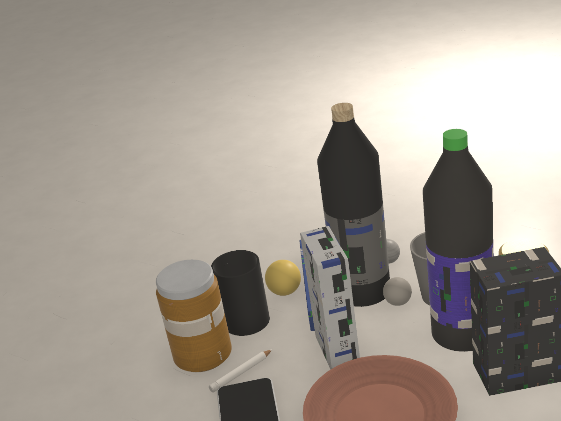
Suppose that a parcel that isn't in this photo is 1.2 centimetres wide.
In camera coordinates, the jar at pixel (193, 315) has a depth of 114.5 centimetres.
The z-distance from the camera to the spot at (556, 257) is 131.8 centimetres.
